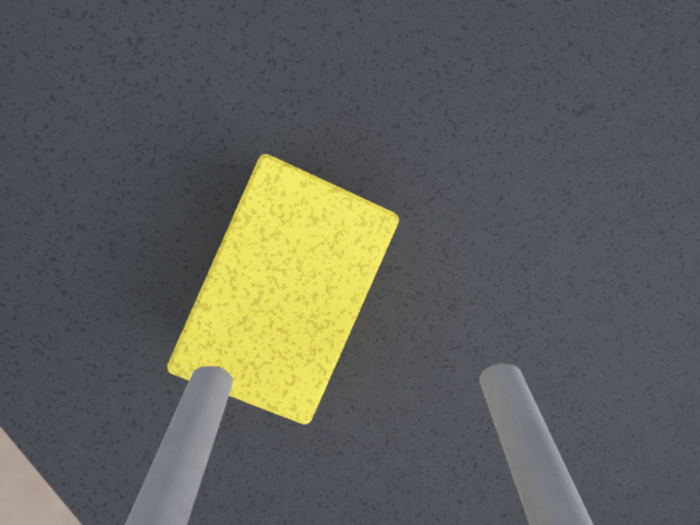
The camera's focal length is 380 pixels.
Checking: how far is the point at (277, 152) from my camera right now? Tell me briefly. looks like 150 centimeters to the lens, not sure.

19.1 centimeters from the camera.

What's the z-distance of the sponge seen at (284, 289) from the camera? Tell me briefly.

Estimated at 15.5 centimeters.

